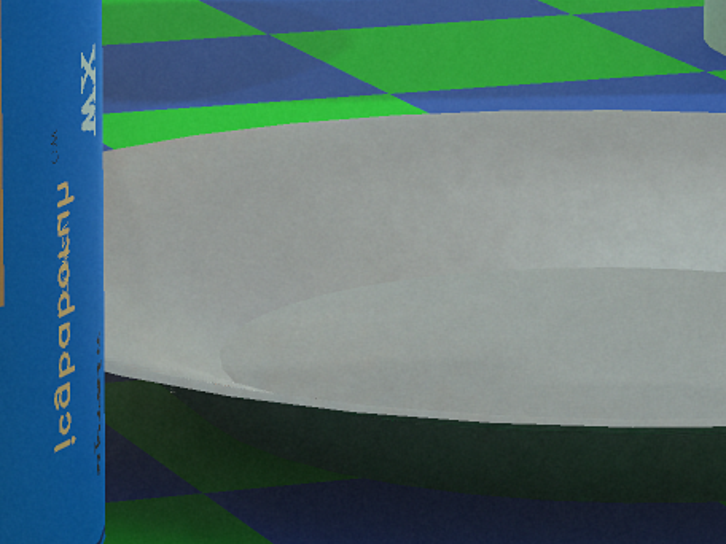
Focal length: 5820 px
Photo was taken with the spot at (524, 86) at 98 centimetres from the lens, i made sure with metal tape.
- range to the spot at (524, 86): 98 centimetres
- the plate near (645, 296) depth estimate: 80.5 centimetres
